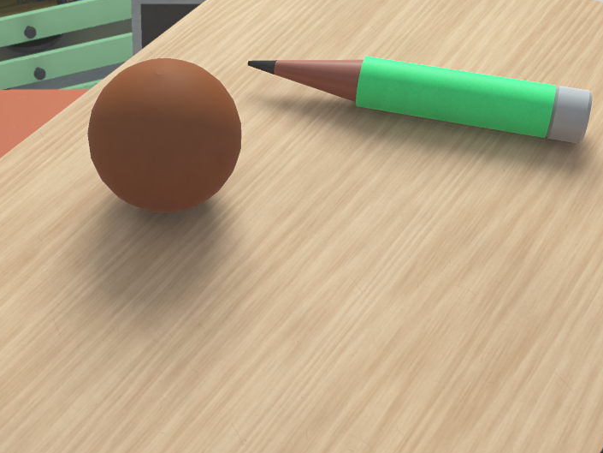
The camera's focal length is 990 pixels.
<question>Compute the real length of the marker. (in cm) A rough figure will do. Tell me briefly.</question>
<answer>About 10cm.</answer>
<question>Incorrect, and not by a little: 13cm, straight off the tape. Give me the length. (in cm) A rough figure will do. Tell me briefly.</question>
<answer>According to the information above, 13cm.</answer>
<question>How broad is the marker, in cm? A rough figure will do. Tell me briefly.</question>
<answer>2cm</answer>
